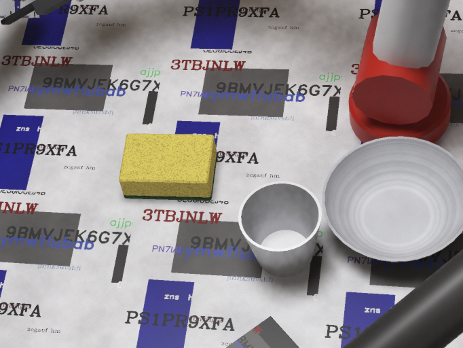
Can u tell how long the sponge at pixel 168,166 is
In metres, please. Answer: About 0.11 m
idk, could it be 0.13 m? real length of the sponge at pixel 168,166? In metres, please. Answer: About 0.11 m
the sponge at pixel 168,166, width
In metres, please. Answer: About 0.08 m
